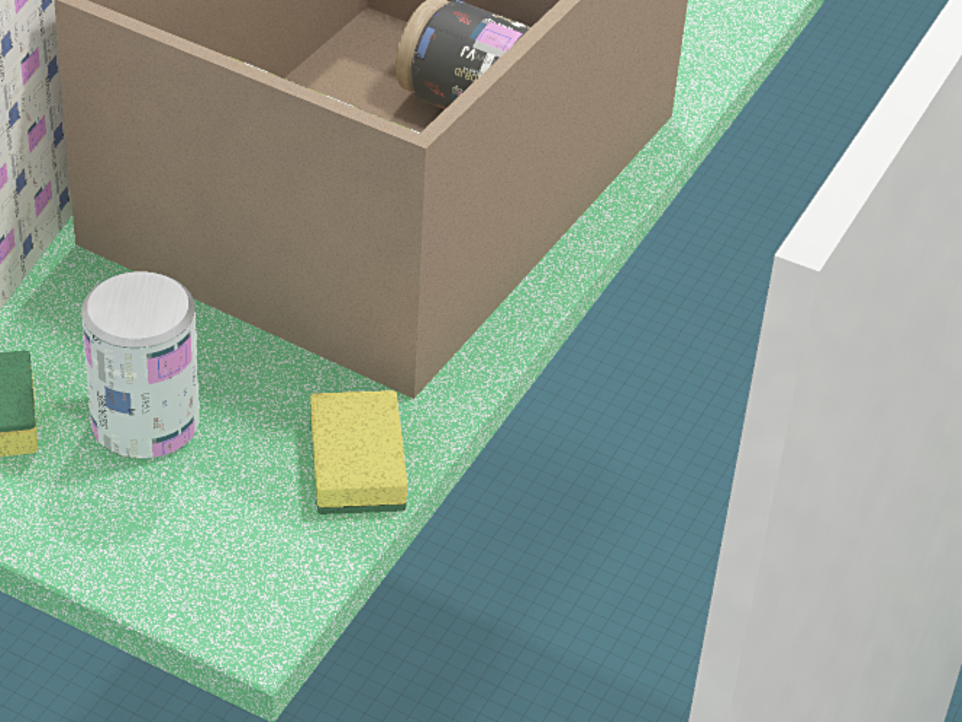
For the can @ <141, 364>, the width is 0.07 metres.
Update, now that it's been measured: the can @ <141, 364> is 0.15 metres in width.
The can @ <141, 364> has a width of 0.15 metres.
